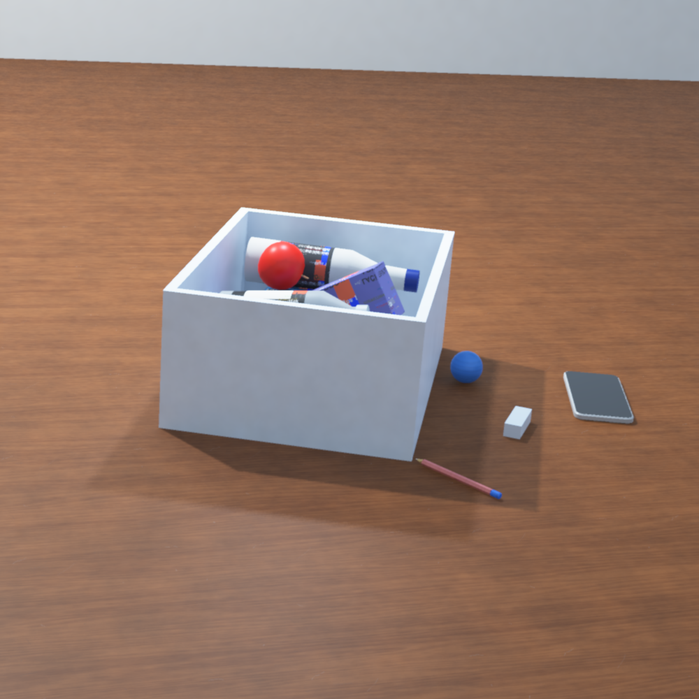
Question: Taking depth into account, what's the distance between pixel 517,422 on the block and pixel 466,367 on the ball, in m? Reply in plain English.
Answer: Around 0.16 m, point to point.

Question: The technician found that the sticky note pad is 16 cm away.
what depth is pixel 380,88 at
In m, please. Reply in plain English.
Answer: The camera is 4.02 m from pixel 380,88.

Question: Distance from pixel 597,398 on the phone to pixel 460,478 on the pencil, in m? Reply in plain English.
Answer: It comes to 0.34 m.

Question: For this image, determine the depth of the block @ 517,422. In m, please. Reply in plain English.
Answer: I'd say 1.69 m.

